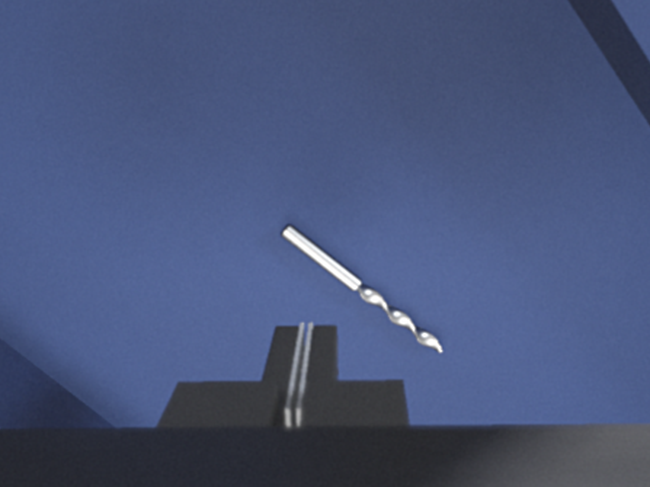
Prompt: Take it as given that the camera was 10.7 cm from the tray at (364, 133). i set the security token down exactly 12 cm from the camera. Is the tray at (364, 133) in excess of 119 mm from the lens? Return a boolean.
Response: false

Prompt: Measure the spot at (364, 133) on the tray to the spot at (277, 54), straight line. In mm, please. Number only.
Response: 22

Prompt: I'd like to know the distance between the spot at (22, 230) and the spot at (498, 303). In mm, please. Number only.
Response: 105

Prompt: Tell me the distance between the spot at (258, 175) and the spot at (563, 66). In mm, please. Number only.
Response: 62

